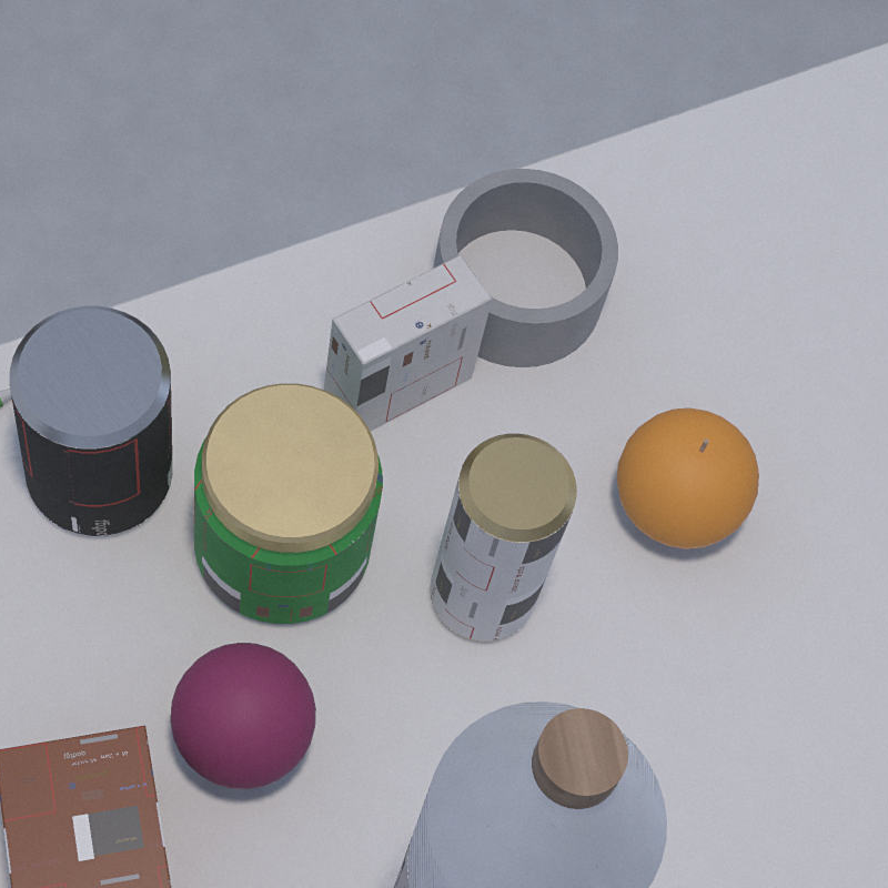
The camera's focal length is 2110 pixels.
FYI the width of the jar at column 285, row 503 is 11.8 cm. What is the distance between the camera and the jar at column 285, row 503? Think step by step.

Physical size = 11.8 cm, as given
Edge pixels: (194, 503), (380, 503)
Size in the image = 380 - 194 = 186 px
Distance from the camera = focal length × physical size / size in the image = 2110 × 11.8 / 186 = 133.9 cm
